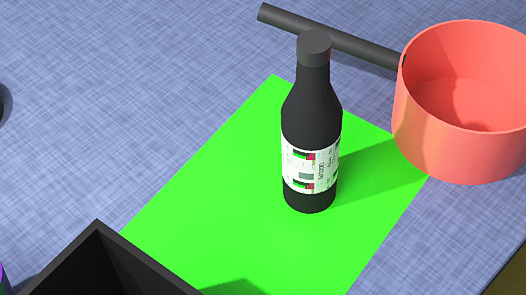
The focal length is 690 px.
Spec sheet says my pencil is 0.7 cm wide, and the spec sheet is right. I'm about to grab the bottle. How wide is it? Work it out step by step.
Depth ≈ 65.4 cm
Opposite edges: (281, 121), (341, 121)
Span in the image = 341 - 281 = 60 px
True span = depth * span in the image / focal length = 65.4 * 60 / 690 = 5.7 cm
